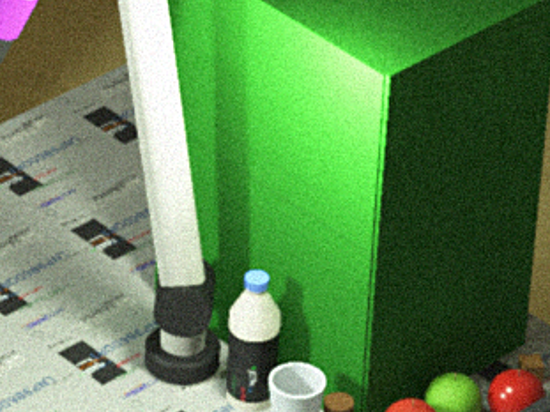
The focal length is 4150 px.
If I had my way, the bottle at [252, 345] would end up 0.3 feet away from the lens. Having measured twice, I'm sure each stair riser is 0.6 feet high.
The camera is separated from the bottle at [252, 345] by 17.5 feet.
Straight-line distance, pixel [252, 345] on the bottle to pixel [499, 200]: 1.2 feet.
